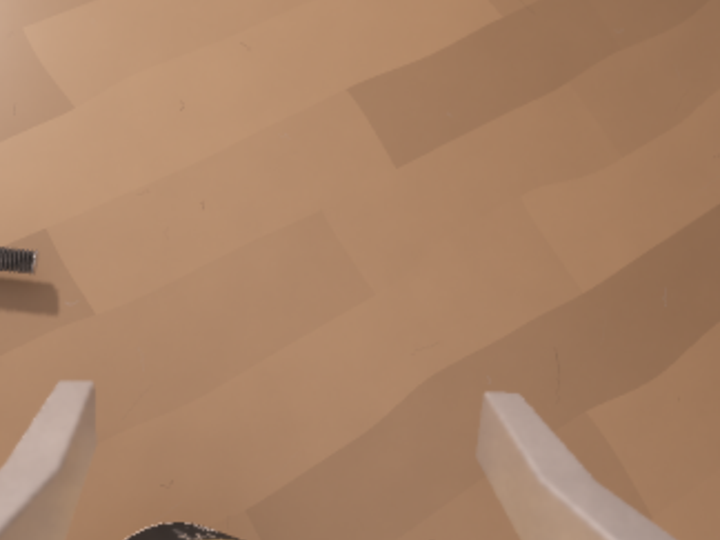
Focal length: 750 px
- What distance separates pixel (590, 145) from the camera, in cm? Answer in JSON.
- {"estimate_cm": 38.8}
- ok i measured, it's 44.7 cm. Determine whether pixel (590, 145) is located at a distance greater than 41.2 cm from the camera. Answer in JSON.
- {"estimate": true}
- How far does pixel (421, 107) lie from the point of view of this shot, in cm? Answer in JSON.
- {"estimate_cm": 42.1}
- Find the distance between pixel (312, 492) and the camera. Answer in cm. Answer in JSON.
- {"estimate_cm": 34.5}
